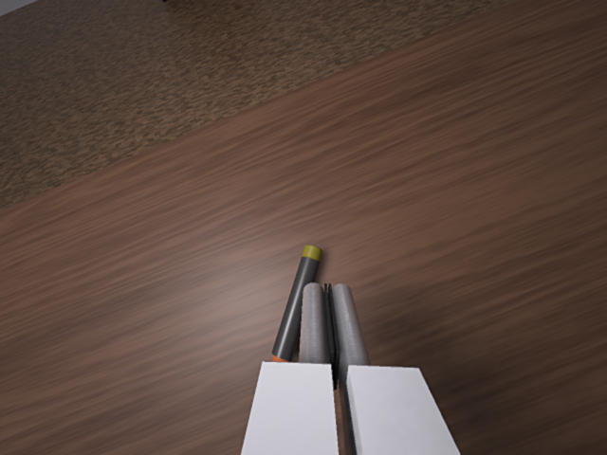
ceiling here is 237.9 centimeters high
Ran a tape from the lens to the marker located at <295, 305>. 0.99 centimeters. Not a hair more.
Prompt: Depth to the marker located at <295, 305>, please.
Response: It looks closer to 18.8 centimeters, so I'd double-check that 0.99 centimeters.

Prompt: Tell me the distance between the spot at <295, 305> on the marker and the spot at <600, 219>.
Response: about 28.3 centimeters

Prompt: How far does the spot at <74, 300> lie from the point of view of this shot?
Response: about 24.5 centimeters

